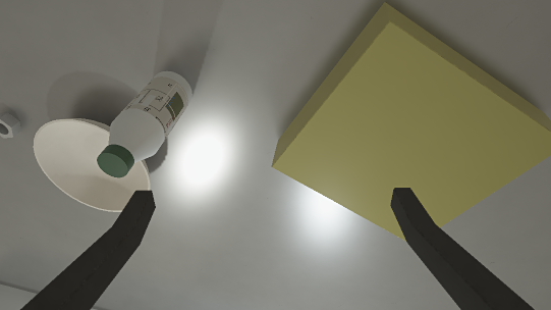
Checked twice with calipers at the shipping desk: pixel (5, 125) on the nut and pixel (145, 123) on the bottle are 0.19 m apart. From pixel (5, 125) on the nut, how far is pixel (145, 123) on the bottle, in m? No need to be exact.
0.19 m
